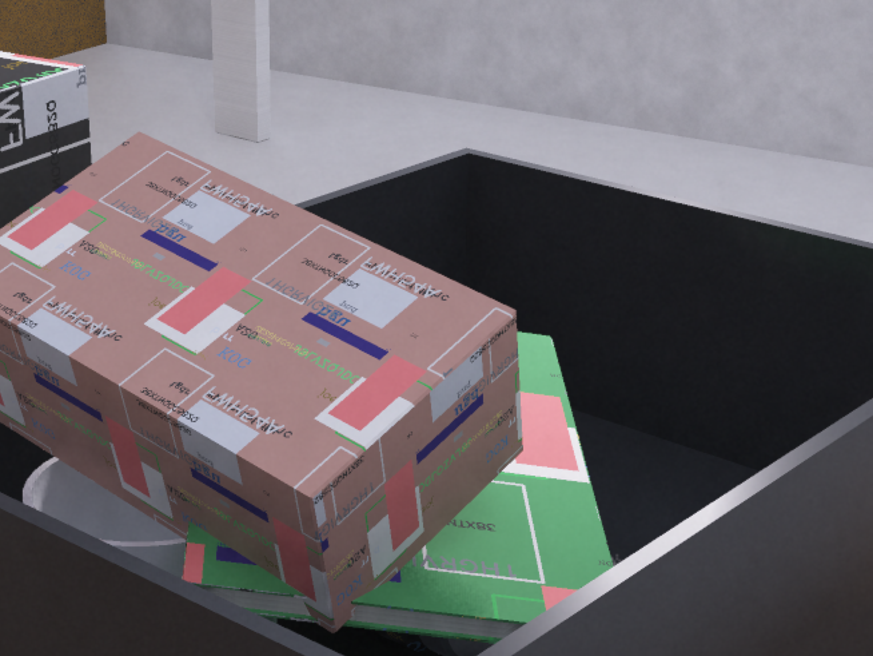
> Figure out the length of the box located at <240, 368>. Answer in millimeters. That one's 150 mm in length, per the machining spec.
150 mm.
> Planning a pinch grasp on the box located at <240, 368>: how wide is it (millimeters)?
93 mm.
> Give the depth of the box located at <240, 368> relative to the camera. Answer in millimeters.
448 mm.
